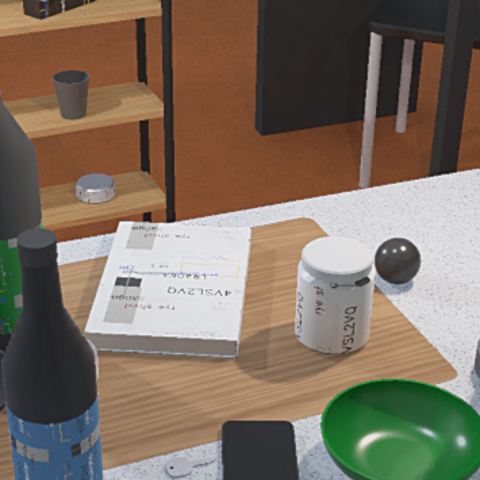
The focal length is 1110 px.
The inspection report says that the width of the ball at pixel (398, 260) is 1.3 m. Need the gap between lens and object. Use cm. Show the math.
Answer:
1.3 m can't be right, so I'll go by the picture.
Actual size ≈ 5.2 cm
Edge pixels: (381, 277), (412, 245)
Apparent size = √((412 - 381)² + (277 - 245)²) = 45 px
Distance = focal length × actual size / apparent size = 1110 × 5.2 / 45 = 128.3 cm
